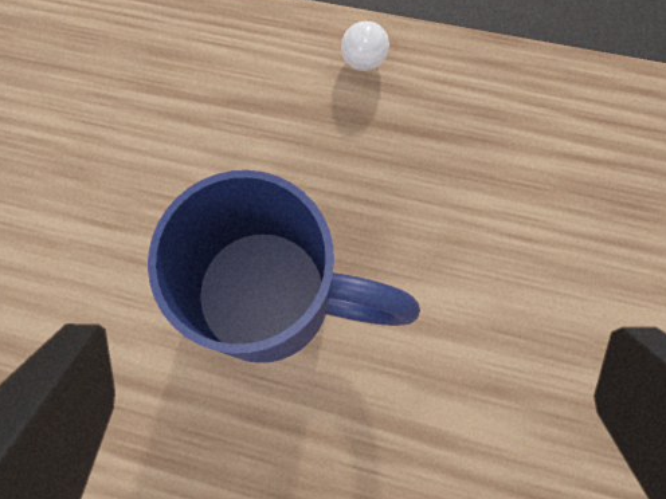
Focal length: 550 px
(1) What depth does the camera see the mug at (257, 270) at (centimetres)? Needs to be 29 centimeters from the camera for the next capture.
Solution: 27.2 centimeters
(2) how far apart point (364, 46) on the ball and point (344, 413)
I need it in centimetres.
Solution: 18.4 centimeters
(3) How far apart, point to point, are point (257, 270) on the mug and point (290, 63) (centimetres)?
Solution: 12.1 centimeters
